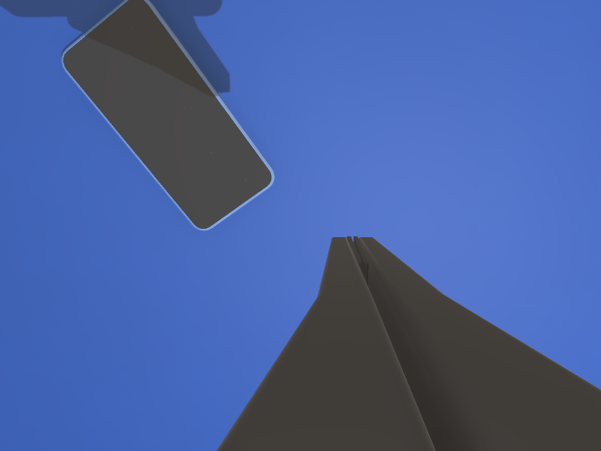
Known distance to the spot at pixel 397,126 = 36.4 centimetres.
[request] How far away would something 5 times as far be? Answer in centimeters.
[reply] 182 centimetres
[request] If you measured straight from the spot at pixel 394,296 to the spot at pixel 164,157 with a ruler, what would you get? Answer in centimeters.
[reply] 29.4 centimetres
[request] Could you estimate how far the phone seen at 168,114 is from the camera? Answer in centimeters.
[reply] 34.5 centimetres
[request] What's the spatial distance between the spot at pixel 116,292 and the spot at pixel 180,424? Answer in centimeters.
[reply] 16.2 centimetres
